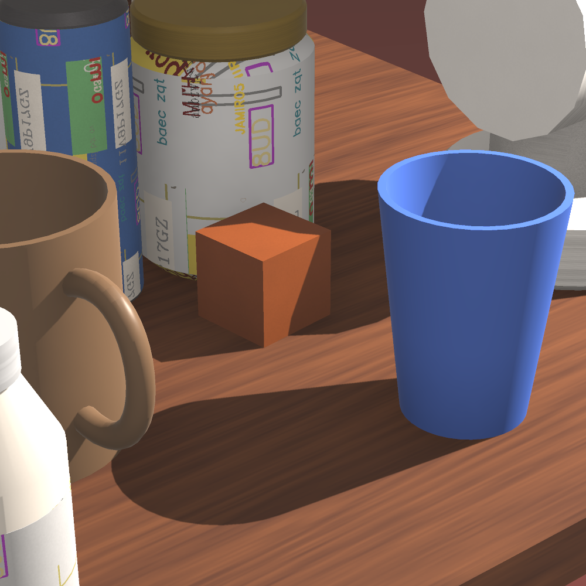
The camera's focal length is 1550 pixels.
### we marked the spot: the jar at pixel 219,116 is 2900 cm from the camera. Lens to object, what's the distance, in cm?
Roughly 64.2 cm. The 2900 cm figure must have the wrong number or unit.

